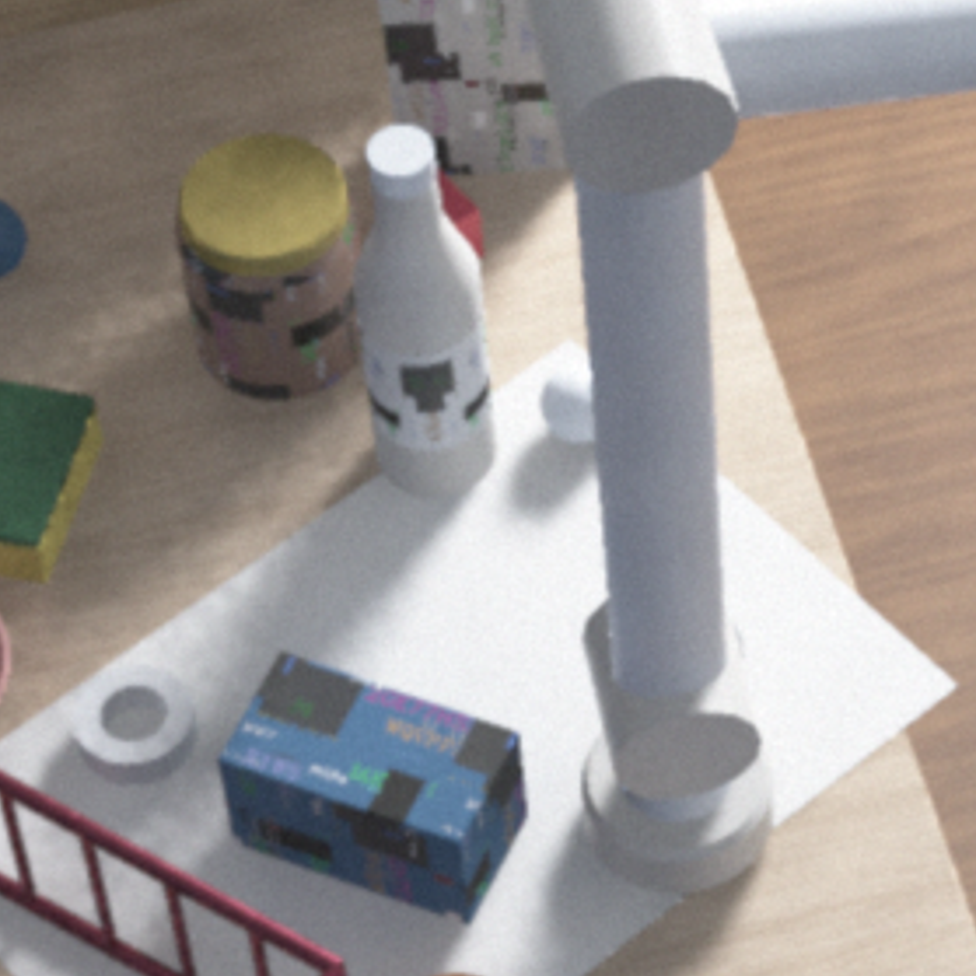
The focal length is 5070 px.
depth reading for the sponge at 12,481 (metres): 2.45
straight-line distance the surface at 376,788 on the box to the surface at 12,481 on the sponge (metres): 0.28
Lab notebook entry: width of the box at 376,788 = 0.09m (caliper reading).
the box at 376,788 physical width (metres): 0.09
